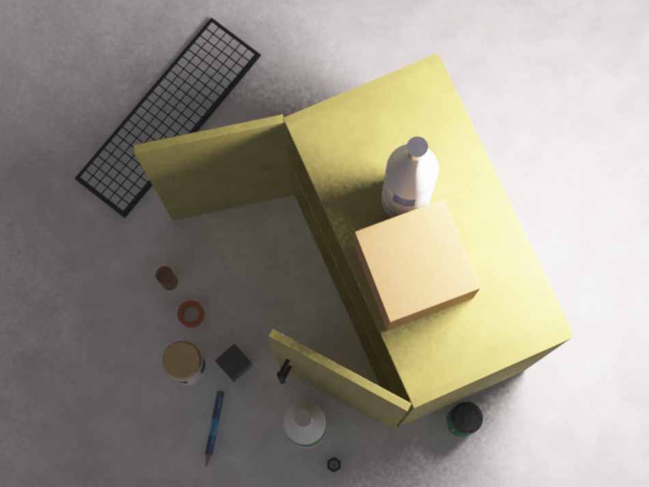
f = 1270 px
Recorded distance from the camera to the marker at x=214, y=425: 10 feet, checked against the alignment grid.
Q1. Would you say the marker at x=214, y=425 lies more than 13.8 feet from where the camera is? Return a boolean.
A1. False

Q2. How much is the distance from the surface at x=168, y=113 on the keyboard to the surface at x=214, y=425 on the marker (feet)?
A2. 2.6

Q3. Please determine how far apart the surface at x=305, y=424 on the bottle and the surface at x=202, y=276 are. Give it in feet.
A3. 2

